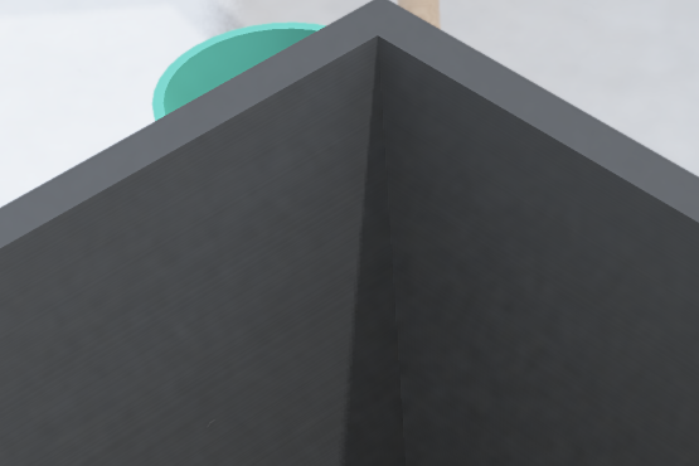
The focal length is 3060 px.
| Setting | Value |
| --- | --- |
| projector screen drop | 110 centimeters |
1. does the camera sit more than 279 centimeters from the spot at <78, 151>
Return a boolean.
False
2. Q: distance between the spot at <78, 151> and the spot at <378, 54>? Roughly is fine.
That's roughly 159 centimeters.
